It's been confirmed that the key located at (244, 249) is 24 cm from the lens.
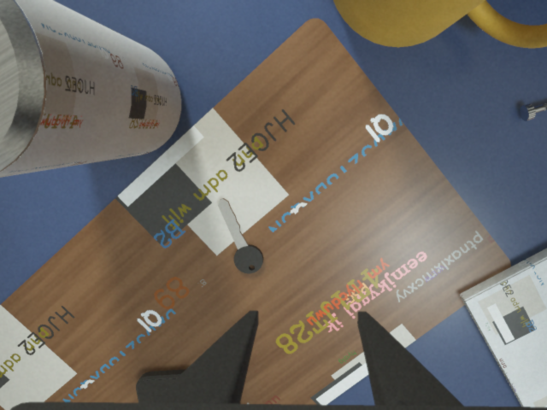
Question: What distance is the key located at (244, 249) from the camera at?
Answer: 24 cm

